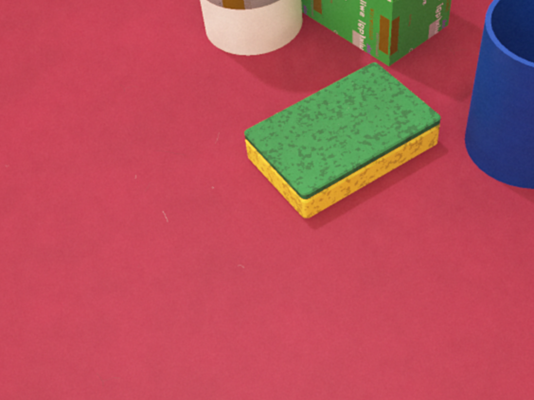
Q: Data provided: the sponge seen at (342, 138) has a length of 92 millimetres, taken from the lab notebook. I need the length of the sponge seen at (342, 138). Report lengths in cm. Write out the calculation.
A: Actual span ≈ 9.2 cm (your figure)
There's nothing to calculate: the length is 9.2 cm.
